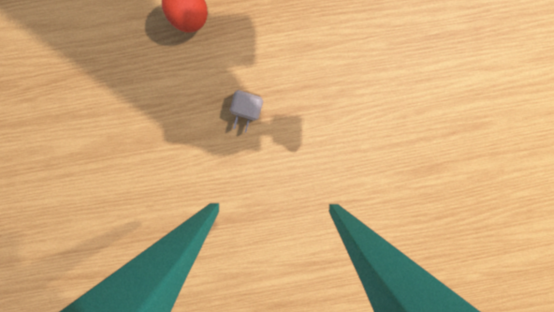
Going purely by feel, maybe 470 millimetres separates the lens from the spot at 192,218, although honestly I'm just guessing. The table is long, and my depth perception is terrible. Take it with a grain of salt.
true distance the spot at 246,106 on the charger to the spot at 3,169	284 millimetres.
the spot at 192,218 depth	128 millimetres.
